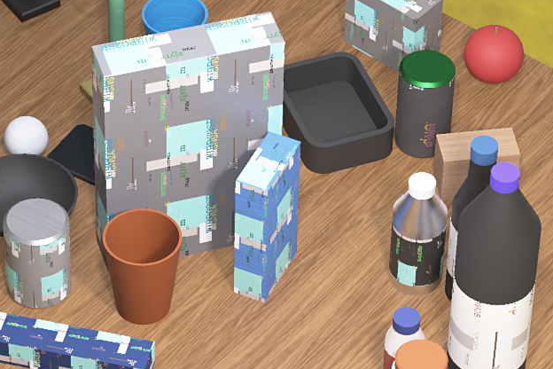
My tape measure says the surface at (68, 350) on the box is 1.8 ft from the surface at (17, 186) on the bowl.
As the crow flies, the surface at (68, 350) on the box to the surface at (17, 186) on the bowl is 1.8 ft.
